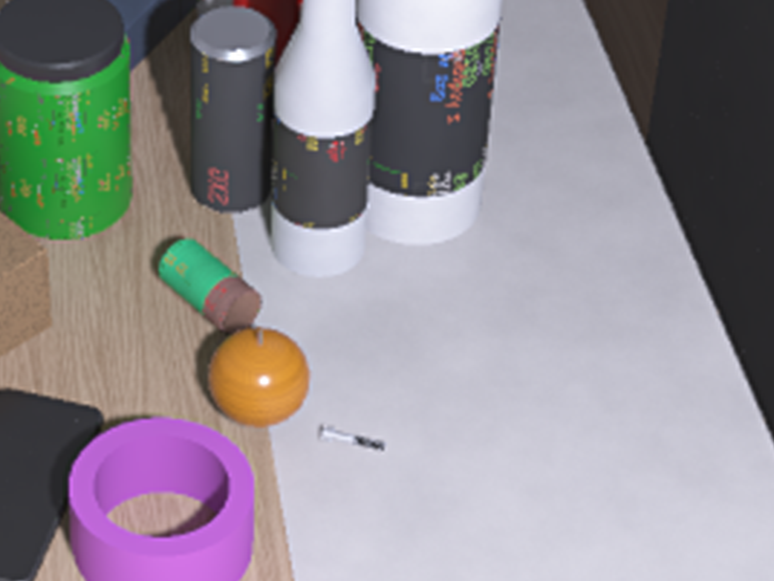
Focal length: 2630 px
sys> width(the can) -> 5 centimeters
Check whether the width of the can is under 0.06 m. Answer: Yes
